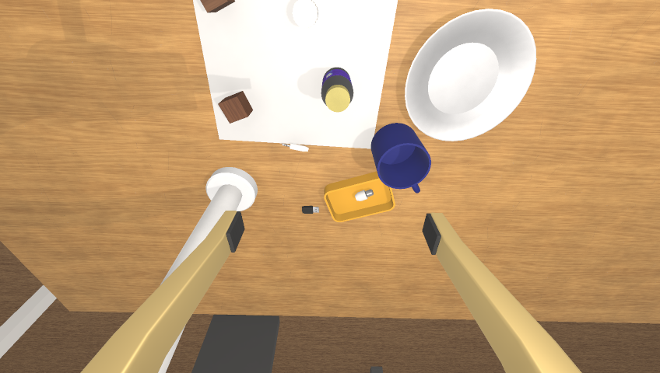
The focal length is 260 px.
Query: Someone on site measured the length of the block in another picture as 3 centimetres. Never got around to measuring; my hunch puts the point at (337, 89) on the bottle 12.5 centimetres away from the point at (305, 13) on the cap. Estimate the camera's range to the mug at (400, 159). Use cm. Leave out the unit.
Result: 46
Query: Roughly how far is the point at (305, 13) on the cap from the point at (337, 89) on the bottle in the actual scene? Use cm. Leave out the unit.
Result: 10.8
